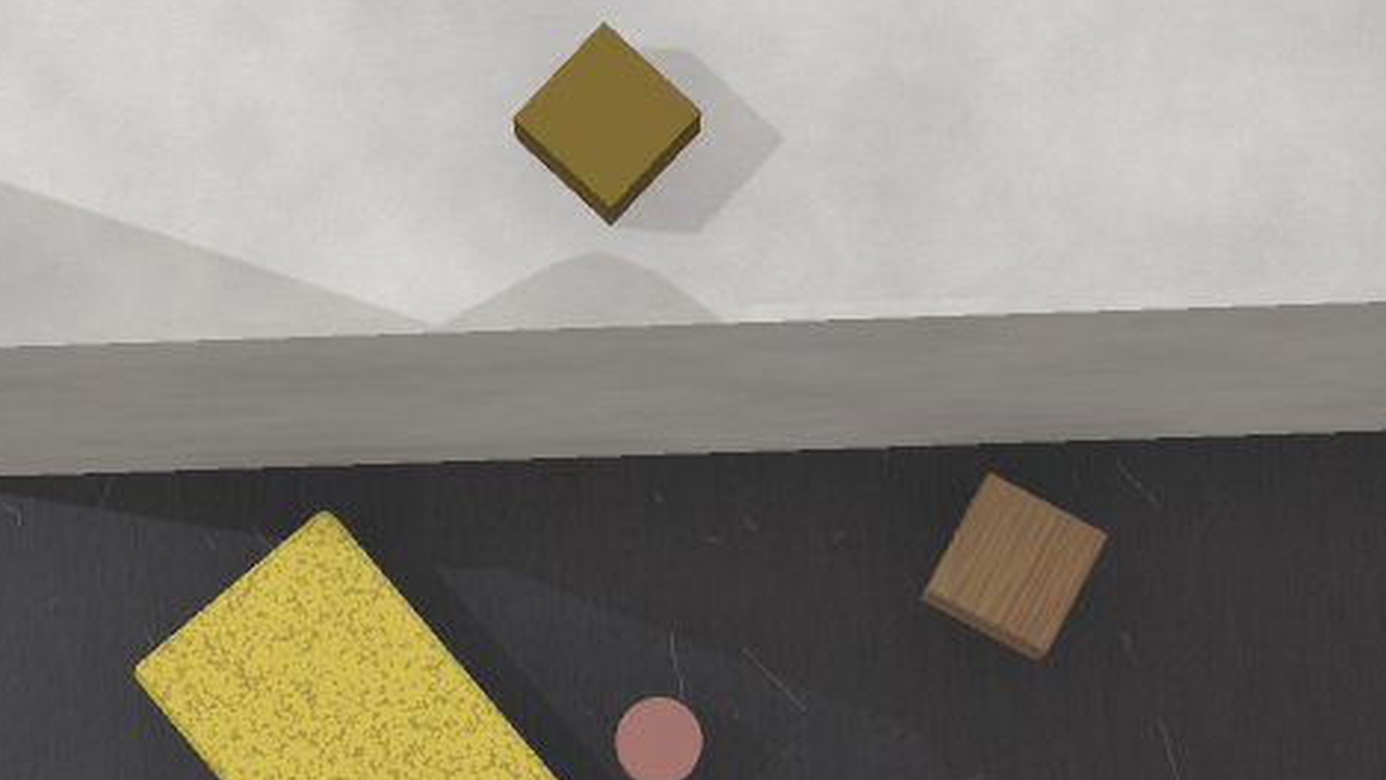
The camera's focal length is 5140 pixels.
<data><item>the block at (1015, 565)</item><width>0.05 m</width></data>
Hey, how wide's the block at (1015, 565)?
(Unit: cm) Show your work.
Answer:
Real size = 5.0 cm, as given
There's nothing to calculate: the width is 5.0 cm.
